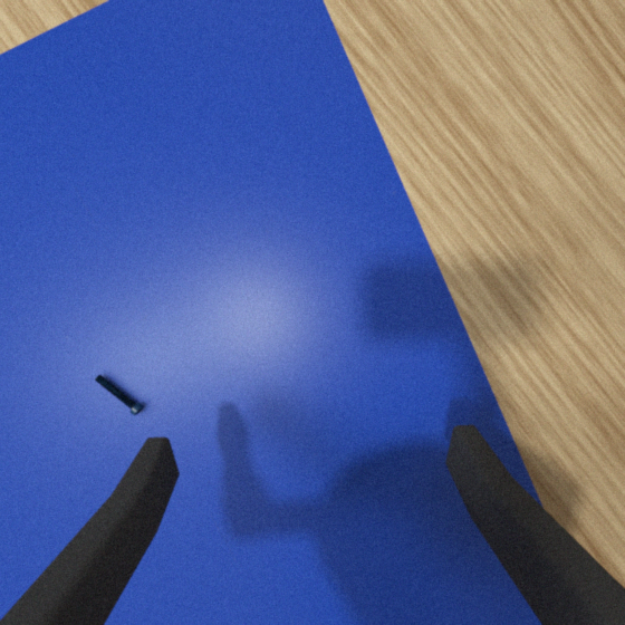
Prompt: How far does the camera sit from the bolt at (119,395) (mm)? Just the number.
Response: 171

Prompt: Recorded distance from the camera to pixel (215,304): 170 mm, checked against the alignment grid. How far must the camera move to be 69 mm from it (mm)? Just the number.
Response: 101

